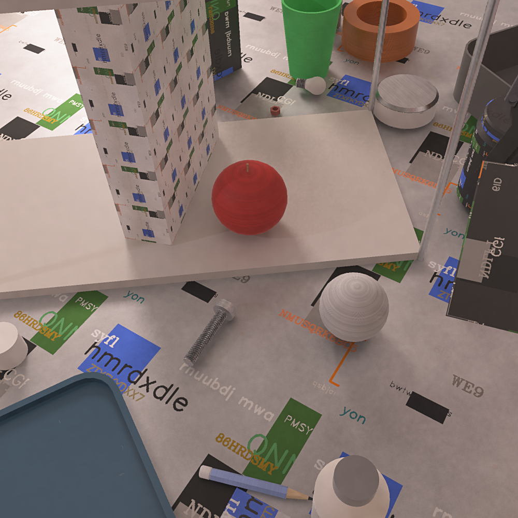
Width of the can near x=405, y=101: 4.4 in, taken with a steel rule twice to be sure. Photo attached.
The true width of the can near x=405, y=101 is 4.4 in.
